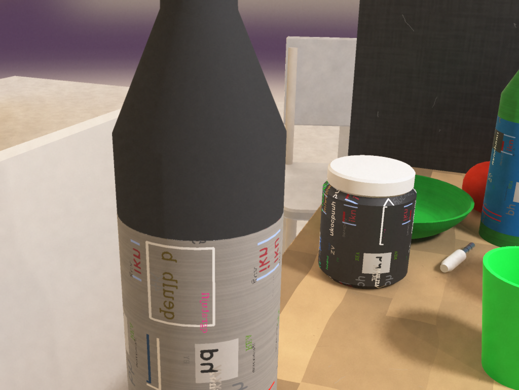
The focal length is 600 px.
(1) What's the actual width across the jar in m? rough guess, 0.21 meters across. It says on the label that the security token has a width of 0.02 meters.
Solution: 0.08 meters.
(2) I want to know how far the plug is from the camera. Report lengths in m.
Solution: 0.55 meters.
